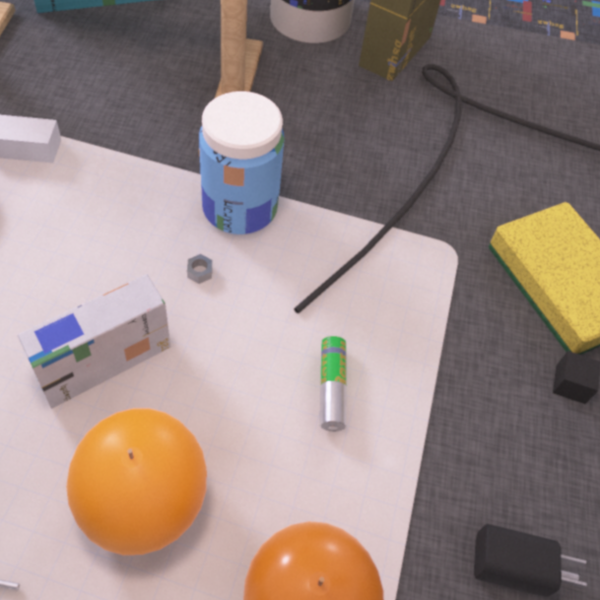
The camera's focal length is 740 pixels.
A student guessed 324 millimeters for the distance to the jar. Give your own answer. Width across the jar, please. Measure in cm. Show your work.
Distance ~ 55.3 cm
Edges: (200, 163), (281, 163)
Size in the image = 281 - 200 = 81 px
Real size = distance * size in the image / focal length = 55.3 * 81 / 740 = 6.1 cm
